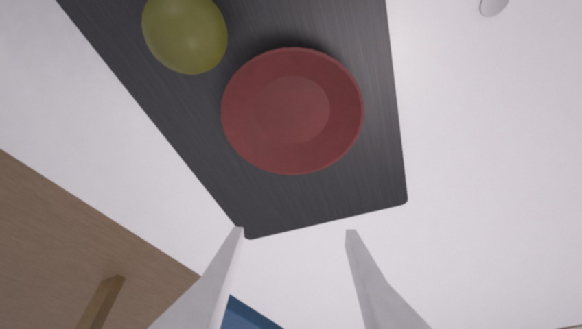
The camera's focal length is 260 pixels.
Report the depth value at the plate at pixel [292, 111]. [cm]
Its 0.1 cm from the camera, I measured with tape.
0.1 cm can't be right. It looks like about 28.2 cm.

